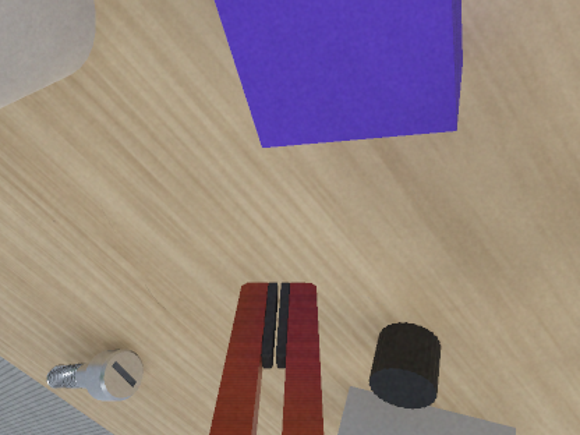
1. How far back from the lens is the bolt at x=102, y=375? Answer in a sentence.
Seen from the camera, the bolt at x=102, y=375 lies at a depth of 320 mm.
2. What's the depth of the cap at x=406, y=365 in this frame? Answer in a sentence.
The scene depth at the cap at x=406, y=365 is 205 mm.
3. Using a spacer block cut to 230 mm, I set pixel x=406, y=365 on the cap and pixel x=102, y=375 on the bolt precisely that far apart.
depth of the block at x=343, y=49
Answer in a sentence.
Seen from the camera, the block at x=343, y=49 lies at a depth of 102 mm.
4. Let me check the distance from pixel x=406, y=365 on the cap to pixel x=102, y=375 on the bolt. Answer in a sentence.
The 3D distance between pixel x=406, y=365 on the cap and pixel x=102, y=375 on the bolt comes to 230 mm.
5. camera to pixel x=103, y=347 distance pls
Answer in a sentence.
Pixel x=103, y=347 has a depth from the camera of 361 mm.
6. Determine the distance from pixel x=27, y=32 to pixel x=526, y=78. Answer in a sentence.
The straight-line distance between pixel x=27, y=32 and pixel x=526, y=78 is 168 mm.
